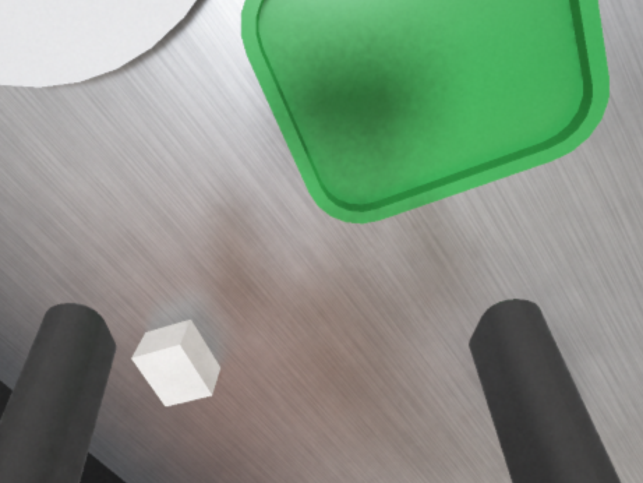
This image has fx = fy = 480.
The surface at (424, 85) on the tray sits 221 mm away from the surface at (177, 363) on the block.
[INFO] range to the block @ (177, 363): 303 mm
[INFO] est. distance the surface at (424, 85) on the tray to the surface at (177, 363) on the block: 221 mm
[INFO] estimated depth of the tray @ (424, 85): 239 mm
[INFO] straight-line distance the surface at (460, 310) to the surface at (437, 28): 167 mm
